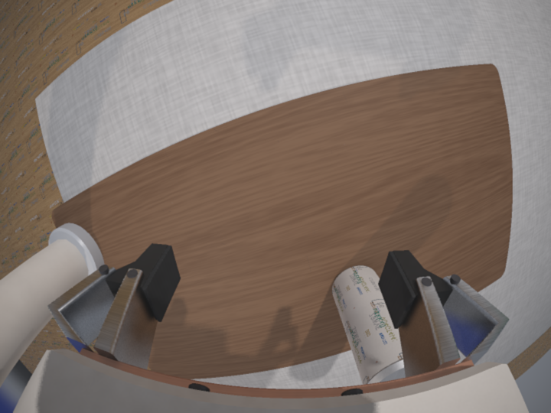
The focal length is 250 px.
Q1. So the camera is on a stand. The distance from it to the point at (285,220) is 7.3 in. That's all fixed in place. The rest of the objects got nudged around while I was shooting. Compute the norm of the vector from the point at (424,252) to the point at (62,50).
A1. 52.9 in

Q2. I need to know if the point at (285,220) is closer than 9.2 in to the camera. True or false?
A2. true

